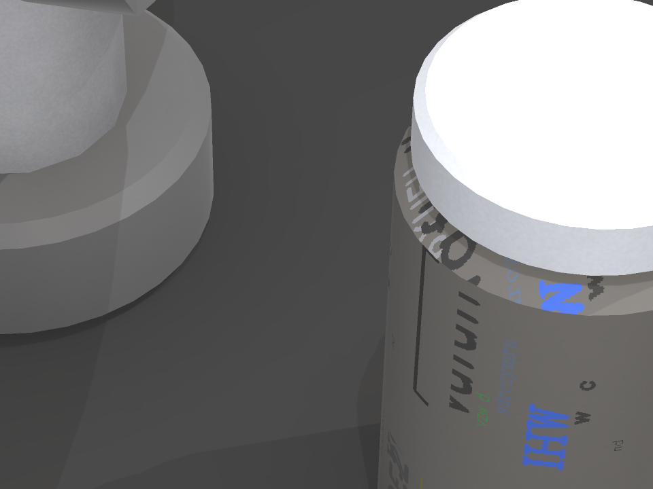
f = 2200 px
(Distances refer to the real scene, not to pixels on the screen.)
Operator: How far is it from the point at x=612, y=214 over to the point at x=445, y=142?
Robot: about 3.2 centimeters
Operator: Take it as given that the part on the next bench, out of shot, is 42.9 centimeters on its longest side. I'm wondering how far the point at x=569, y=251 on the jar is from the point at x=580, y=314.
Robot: about 1.3 centimeters
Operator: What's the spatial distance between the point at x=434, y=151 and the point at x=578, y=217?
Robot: about 2.8 centimeters
